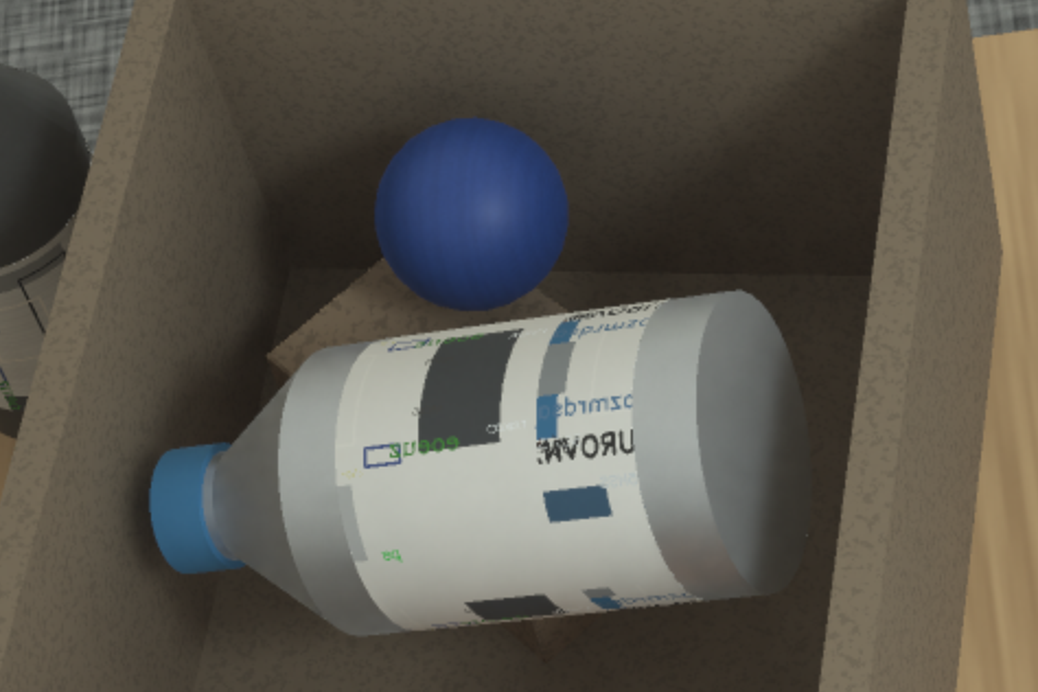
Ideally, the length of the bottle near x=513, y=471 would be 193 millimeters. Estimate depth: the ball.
923 millimeters
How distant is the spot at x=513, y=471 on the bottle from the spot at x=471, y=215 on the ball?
97 millimeters
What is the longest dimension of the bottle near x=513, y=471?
154 millimeters
